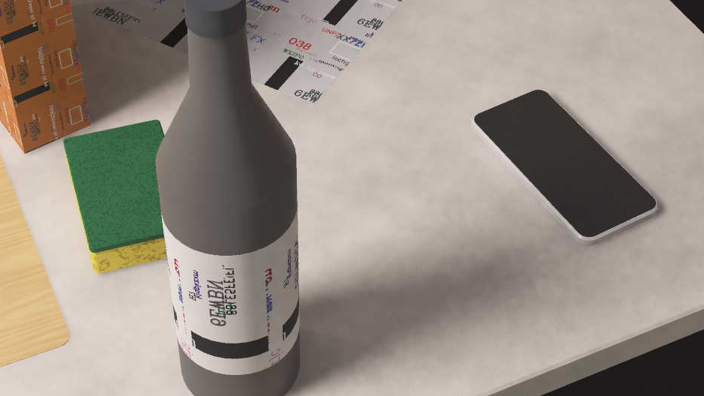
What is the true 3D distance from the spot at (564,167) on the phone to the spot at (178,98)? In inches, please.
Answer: Estimated: 11.5 inches.
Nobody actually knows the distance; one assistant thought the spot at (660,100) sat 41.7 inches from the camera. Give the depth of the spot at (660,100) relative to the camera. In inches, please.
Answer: Maybe 41.1 inches.
